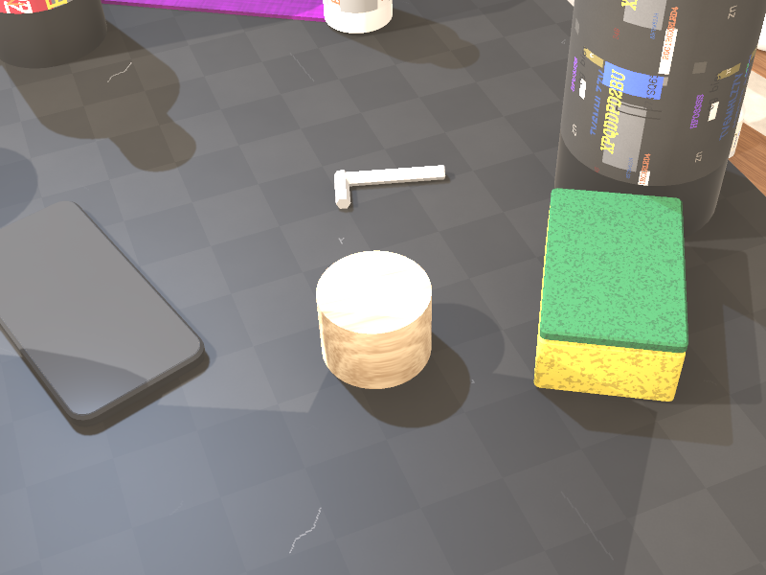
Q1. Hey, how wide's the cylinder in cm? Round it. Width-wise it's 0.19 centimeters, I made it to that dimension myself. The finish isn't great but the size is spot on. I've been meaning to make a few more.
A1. Roughly 5 centimeters. The 0.19 centimeters figure must have the wrong number or unit.

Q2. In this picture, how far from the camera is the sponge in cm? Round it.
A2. 48 centimeters

